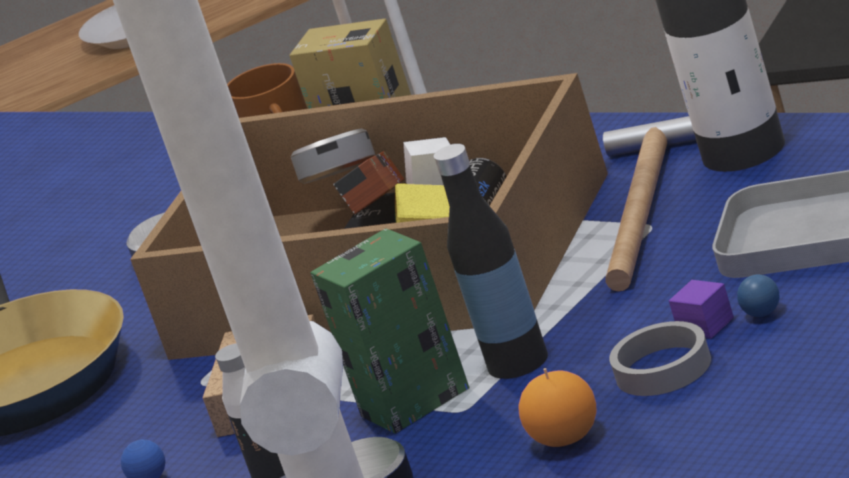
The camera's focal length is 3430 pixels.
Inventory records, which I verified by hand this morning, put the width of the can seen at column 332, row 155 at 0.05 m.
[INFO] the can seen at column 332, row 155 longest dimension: 0.12 m
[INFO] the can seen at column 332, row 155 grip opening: 0.05 m
